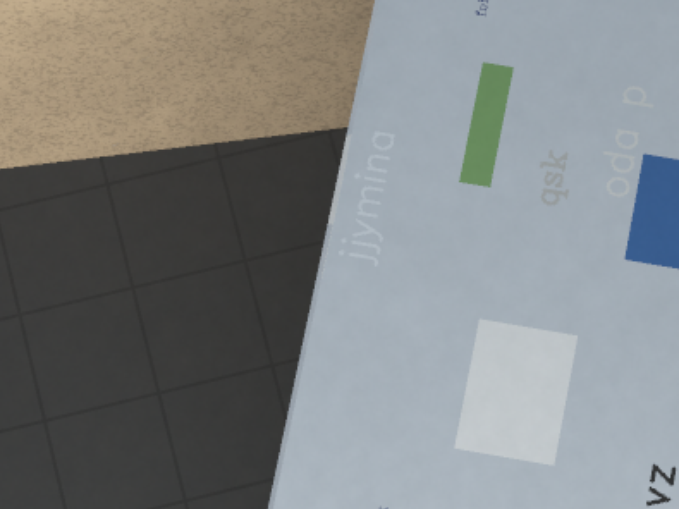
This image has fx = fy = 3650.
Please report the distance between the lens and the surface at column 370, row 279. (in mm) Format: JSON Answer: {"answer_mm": 517}
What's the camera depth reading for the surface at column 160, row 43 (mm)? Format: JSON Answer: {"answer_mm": 708}
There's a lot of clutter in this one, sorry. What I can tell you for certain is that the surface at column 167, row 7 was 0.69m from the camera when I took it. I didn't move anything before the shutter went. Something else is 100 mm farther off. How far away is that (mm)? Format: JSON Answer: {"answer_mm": 790}
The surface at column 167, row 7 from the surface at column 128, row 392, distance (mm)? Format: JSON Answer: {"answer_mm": 85}
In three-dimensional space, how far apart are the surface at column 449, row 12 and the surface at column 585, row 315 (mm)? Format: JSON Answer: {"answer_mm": 51}
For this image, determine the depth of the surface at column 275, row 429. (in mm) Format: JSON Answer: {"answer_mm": 727}
